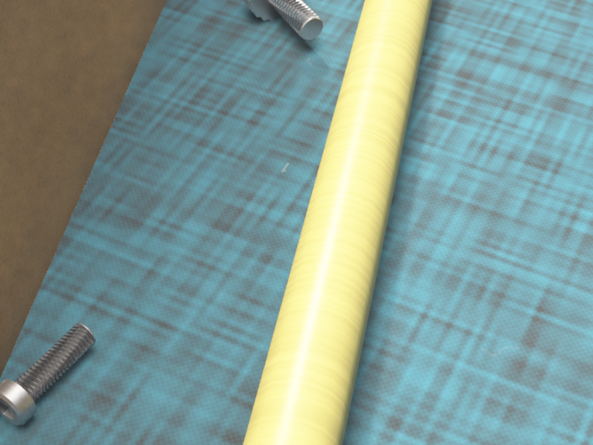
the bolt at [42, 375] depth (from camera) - 0.306 metres
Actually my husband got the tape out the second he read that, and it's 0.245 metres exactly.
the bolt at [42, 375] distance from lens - 0.245 metres
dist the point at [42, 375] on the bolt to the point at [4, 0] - 0.08 metres
